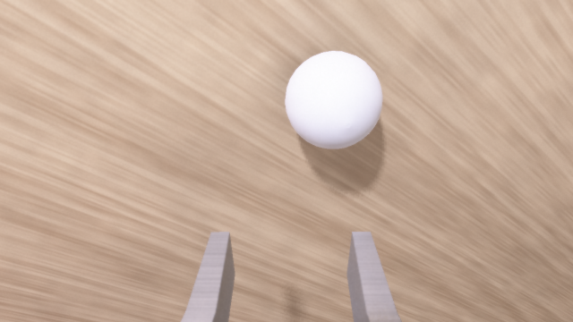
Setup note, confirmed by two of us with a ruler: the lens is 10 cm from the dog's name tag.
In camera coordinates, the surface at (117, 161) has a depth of 18 cm.
